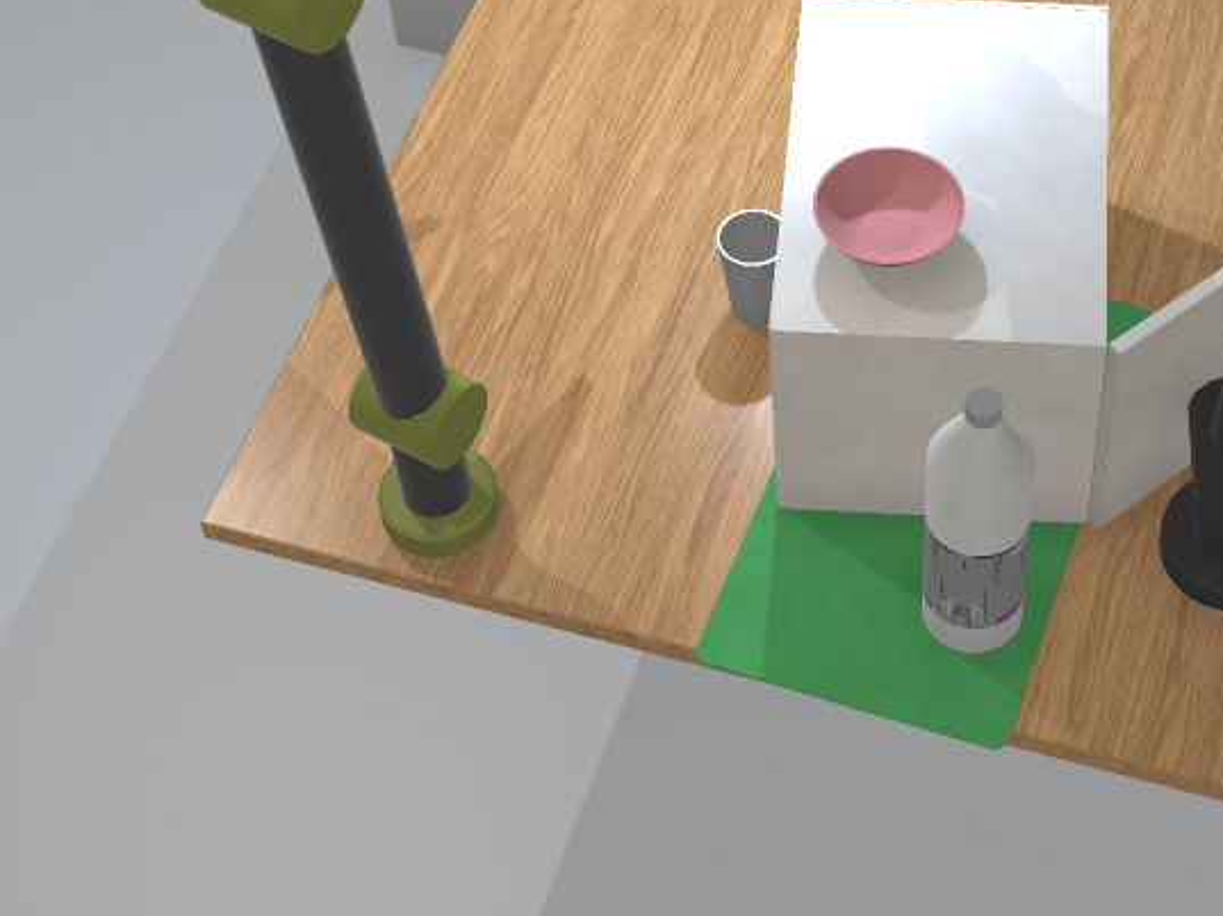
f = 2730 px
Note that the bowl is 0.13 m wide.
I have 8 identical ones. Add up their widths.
It works out to 1.04 m.
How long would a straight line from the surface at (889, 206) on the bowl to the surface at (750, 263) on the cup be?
I get 0.3 m.
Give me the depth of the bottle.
Depth: 2.26 m.
